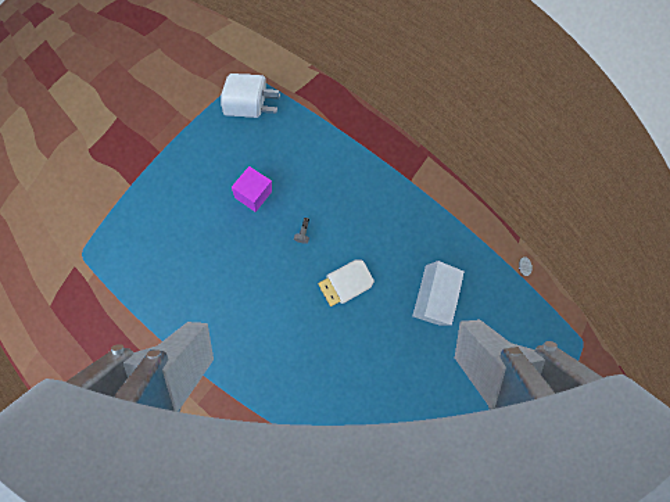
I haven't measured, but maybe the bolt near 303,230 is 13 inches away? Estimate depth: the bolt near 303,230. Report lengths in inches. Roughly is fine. 12
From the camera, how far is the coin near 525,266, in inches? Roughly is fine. 14
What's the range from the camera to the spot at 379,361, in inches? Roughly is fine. 11
